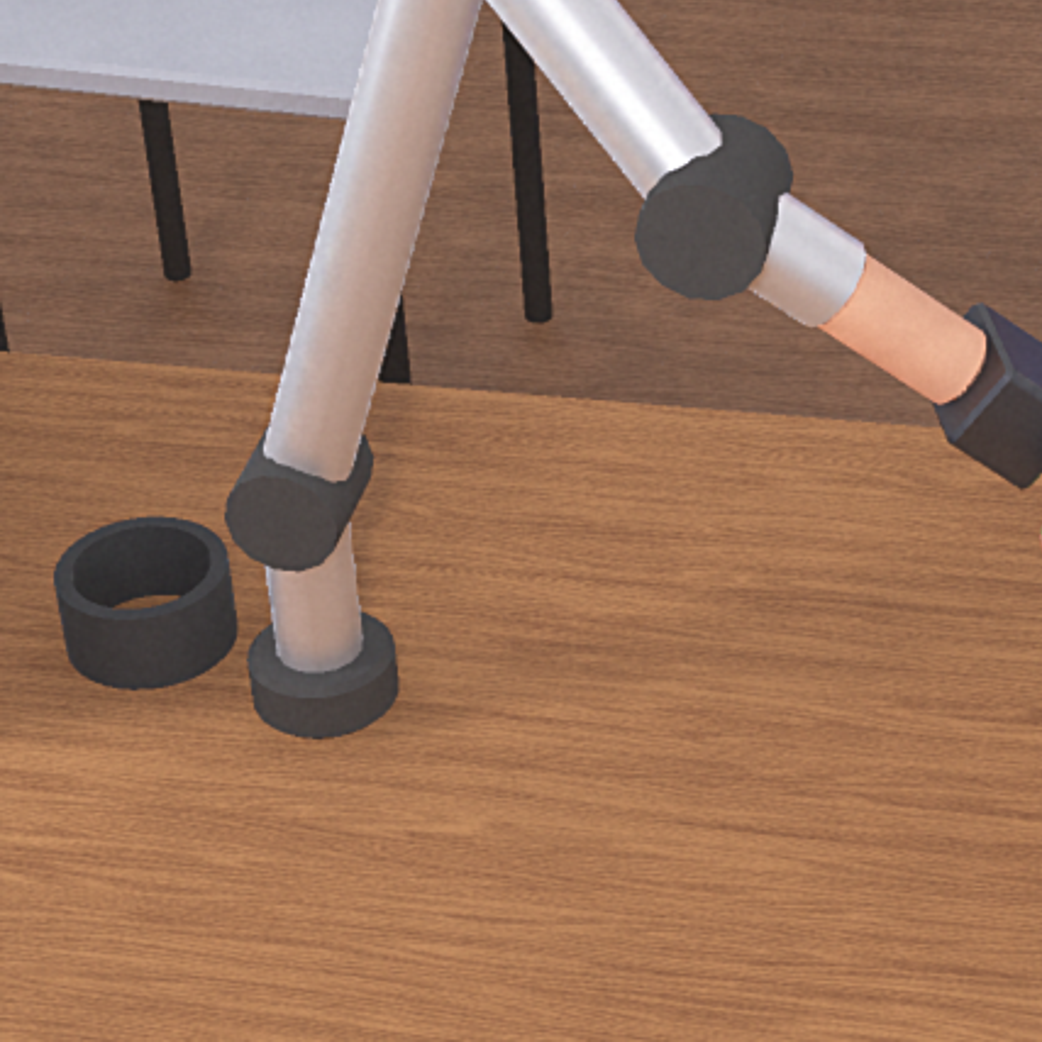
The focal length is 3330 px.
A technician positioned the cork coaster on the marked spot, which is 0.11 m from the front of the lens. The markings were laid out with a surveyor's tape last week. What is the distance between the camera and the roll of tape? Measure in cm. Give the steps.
True span ≈ 9.2 cm
Endpoints: (62, 617), (233, 588)
Span in the image = √((233 - 62)² + (617 - 588)²) = 173 px
Distance from the camera = focal length · true span / span in the image = 3330 · 9.2 / 173 = 177.1 cm
